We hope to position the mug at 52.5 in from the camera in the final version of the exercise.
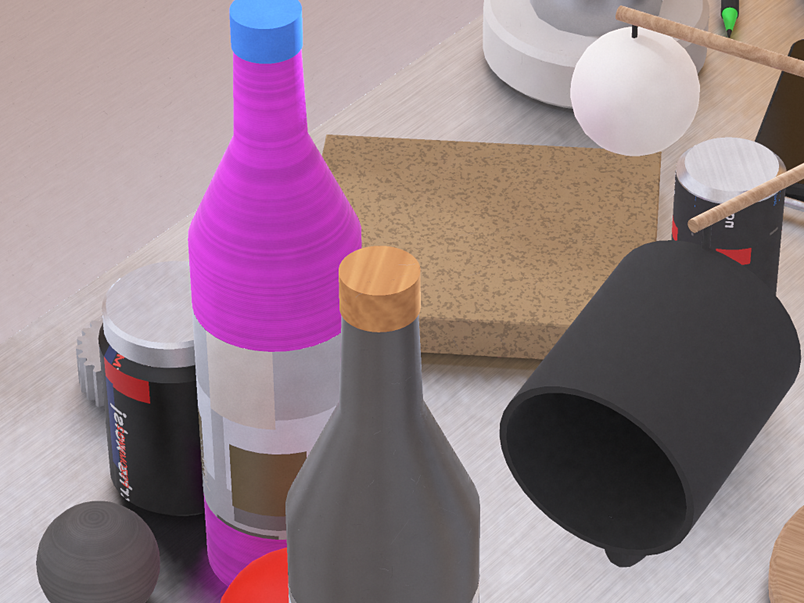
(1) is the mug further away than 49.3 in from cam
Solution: No.
